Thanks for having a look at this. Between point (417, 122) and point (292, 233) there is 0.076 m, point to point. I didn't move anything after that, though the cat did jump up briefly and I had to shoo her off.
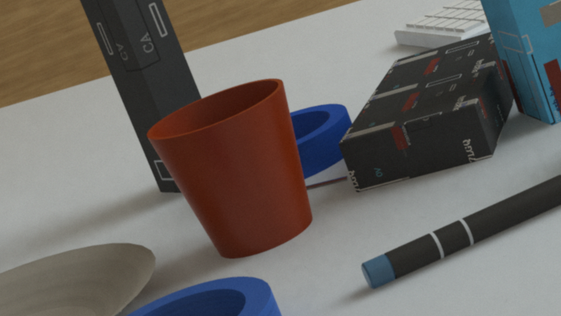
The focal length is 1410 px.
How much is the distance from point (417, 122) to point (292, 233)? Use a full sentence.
A straight line from point (417, 122) to point (292, 233) would be 0.076 m long.
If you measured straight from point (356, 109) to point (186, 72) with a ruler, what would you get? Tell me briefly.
Straight-line distance, point (356, 109) to point (186, 72): 0.105 m.
